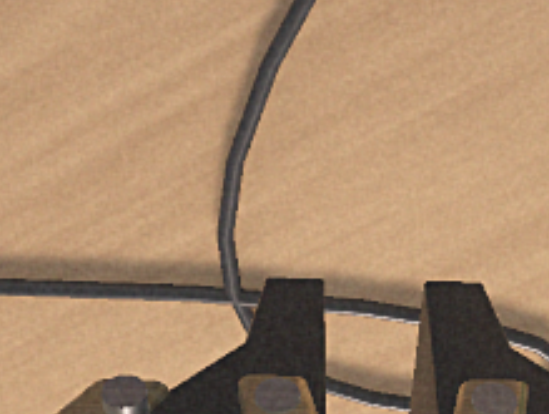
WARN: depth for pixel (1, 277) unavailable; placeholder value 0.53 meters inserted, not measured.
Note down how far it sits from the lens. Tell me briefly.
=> It's 0.297 meters away.
